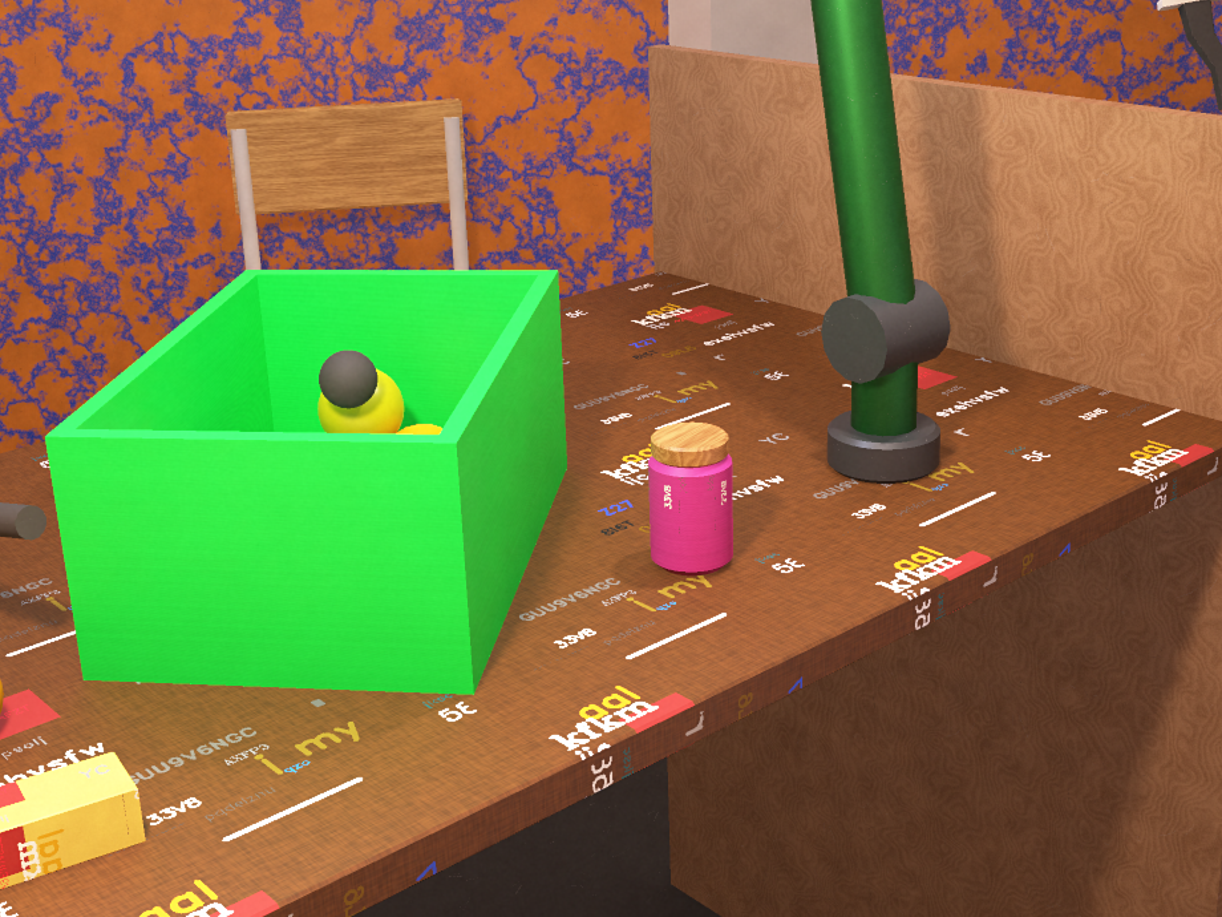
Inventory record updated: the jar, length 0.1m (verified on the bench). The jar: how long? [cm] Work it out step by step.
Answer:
Real size: about 10.0 cm (from the question)
No estimate is needed, so the answer is 10.0 cm.
